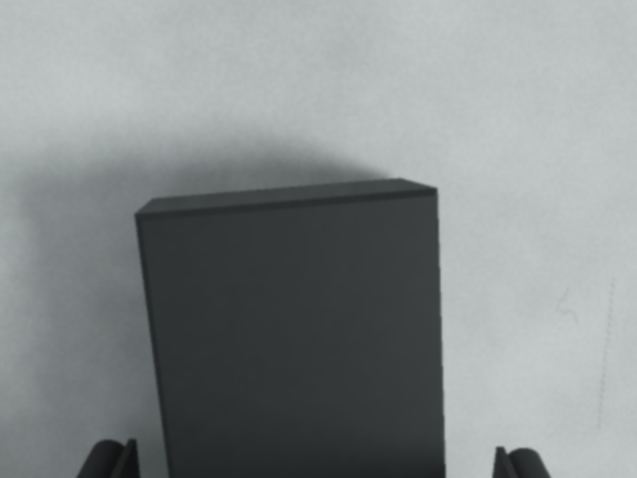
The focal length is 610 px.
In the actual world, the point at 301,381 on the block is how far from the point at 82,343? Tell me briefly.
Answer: ~4.6 cm
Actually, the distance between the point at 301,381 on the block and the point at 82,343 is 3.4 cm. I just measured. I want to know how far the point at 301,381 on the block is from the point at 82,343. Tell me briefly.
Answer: Straight line: 3.4 cm.
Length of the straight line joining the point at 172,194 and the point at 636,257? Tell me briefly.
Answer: I get 7.1 cm.
